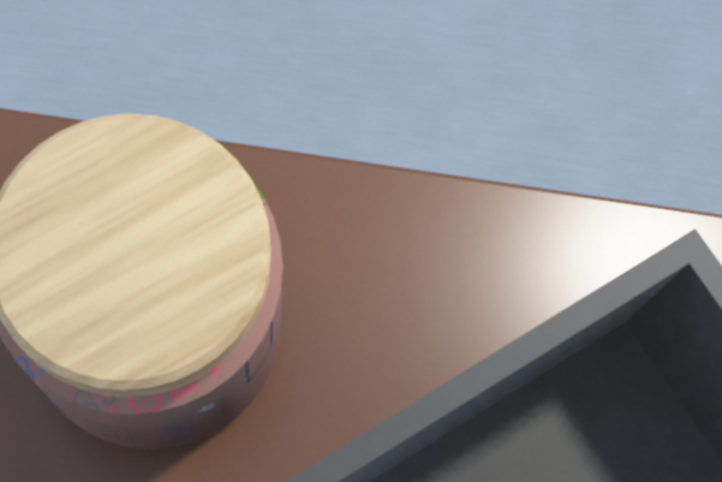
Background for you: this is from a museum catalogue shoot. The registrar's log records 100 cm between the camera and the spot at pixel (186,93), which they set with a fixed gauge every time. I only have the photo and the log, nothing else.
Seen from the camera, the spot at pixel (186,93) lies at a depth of 100 cm.
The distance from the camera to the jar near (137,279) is 28.3 cm.
